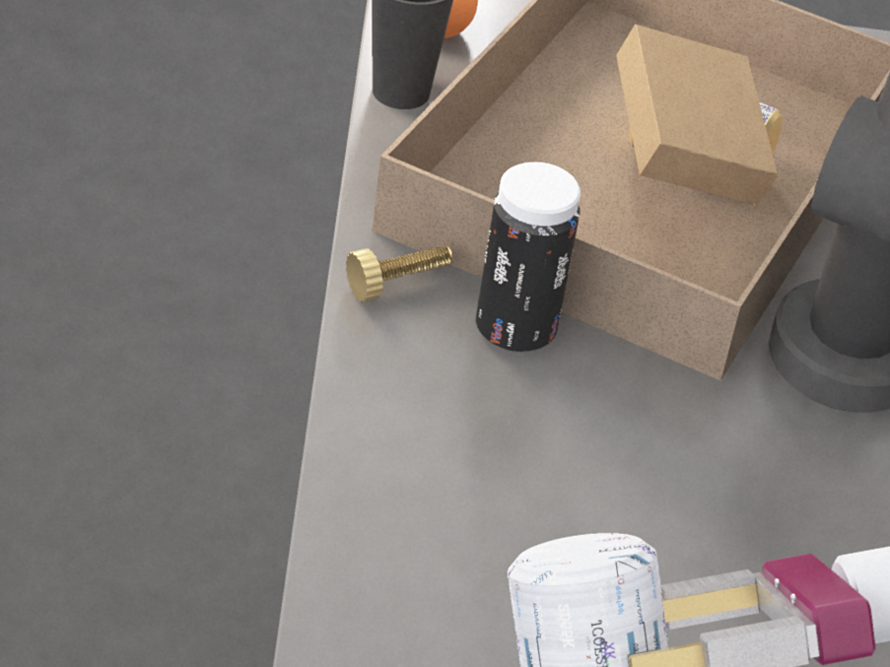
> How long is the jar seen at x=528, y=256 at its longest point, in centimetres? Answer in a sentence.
It comes to about 14 centimeters.
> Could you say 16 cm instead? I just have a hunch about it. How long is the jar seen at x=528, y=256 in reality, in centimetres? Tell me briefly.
About 14 centimeters.
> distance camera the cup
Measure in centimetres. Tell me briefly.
Roughly 172 centimeters.
